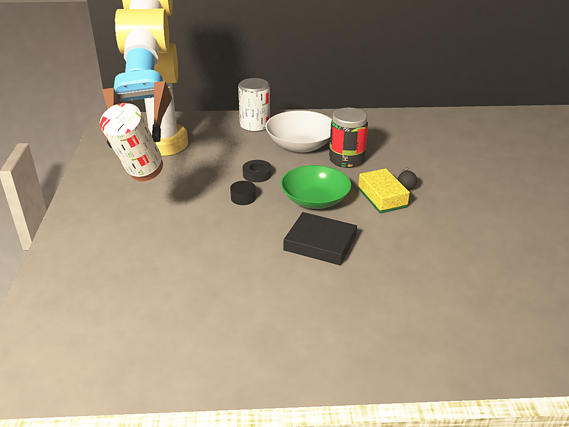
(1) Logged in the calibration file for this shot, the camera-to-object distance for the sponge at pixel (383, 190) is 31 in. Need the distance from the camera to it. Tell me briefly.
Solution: The stated value is 31 in.
